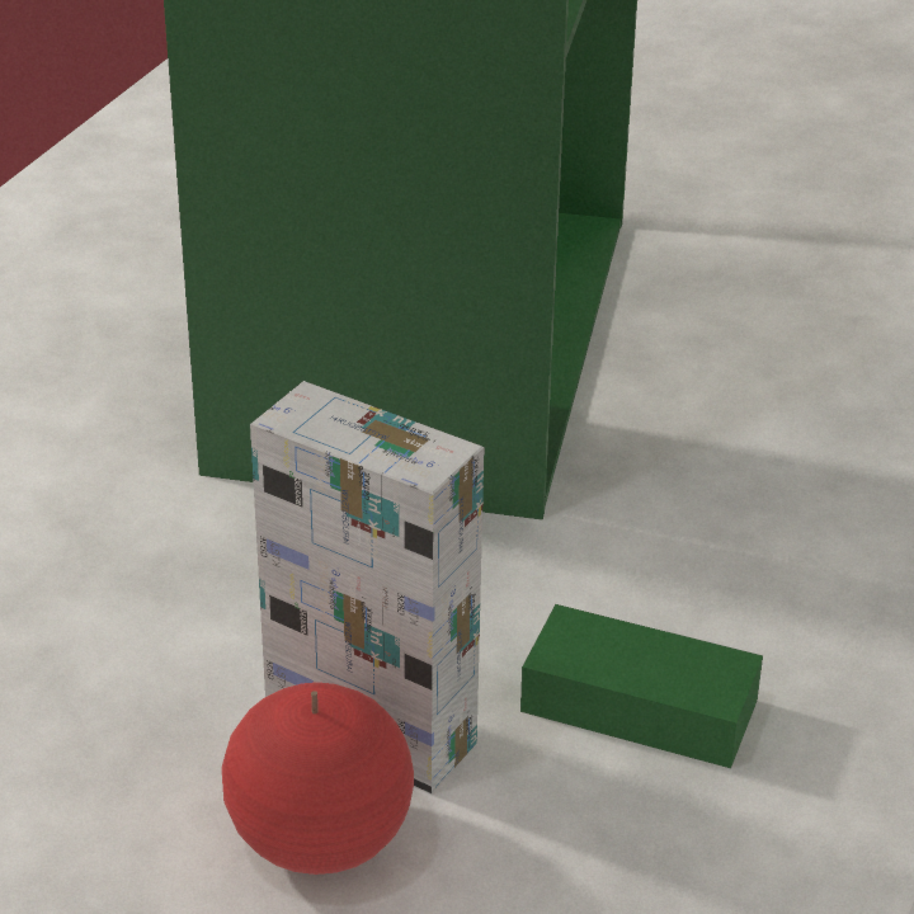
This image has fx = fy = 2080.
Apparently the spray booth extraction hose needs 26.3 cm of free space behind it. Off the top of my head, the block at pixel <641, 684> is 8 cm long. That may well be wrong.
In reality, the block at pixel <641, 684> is 5.3 cm wide.
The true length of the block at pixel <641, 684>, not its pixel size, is 10 cm.
